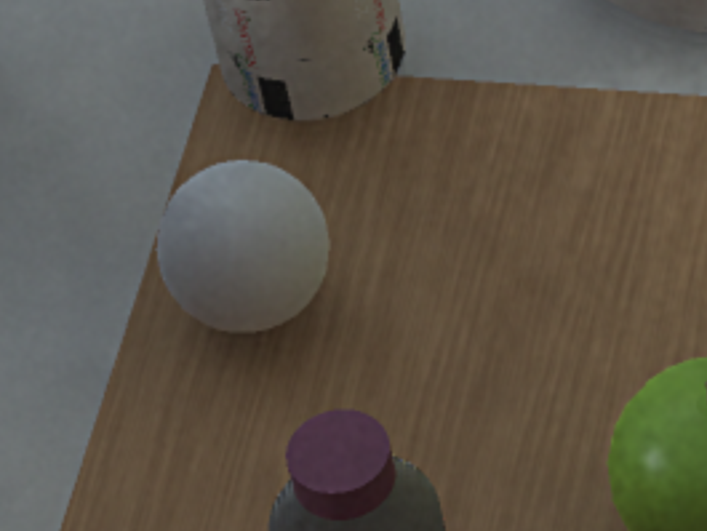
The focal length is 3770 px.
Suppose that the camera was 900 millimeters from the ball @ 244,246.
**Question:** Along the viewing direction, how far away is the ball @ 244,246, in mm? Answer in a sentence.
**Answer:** The depth at the ball @ 244,246 is 900 millimeters.

